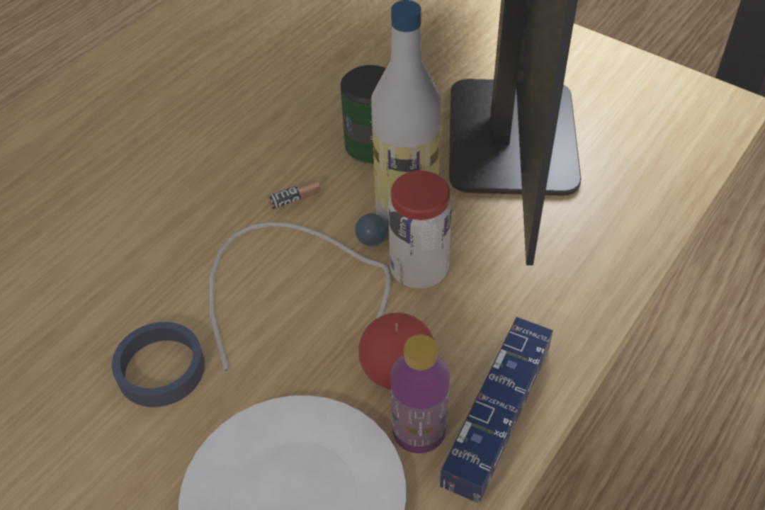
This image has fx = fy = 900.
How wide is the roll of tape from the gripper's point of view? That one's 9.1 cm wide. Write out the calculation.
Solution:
Real size = 9.1 cm (as stated)
No estimate is needed, so the answer is 9.1 cm.
